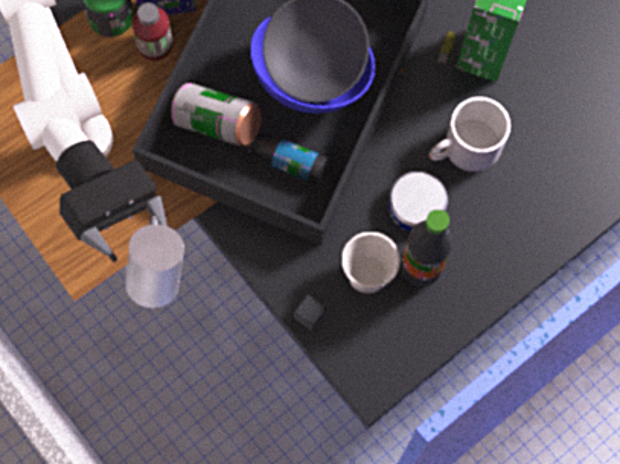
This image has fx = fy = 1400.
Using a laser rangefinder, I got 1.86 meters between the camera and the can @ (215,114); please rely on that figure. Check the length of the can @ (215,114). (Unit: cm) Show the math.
Depth = 186.0 cm, as given
Edge pixels: (172, 101), (258, 127)
Size in pixels = sqrt((258 - 172)^2 + (127 - 101)^2) = 90 px
True size = depth * size in pixels / focal length = 186.0 * 90 / 1400 = 12.0 cm
